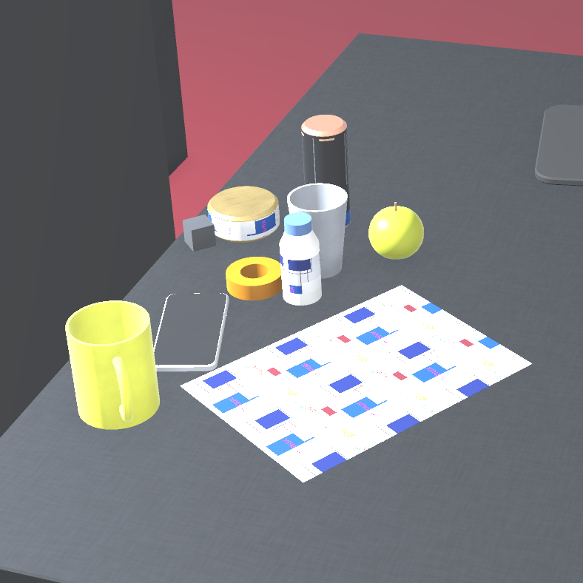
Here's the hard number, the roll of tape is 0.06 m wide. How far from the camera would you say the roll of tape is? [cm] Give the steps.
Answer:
True size = 6.0 cm, as given
Edges: (227, 280), (280, 276)
Size in the image = √((280 − 227)² + (280 − 276)²) = 53 px
Focal length ≈ 1560 px
Distance = focal length × true size / size in the image = 1560 × 6.0 / 53 = 176.6 cm
